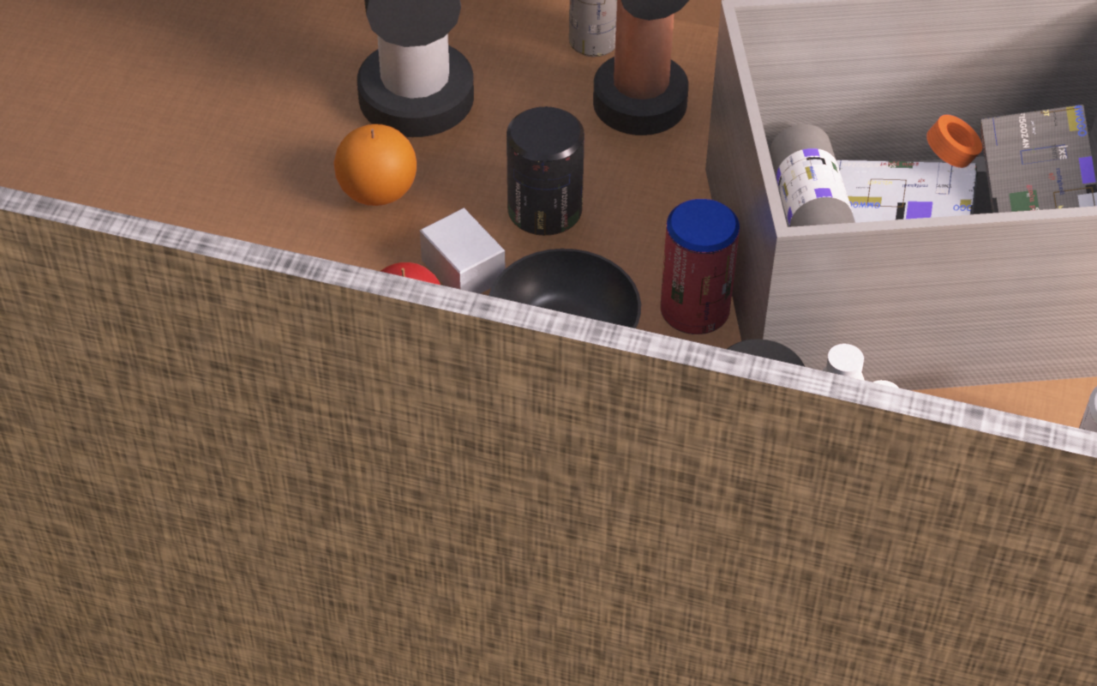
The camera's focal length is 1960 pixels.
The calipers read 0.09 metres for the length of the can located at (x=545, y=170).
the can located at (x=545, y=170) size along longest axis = 0.09 metres
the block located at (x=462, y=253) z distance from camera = 1.32 metres
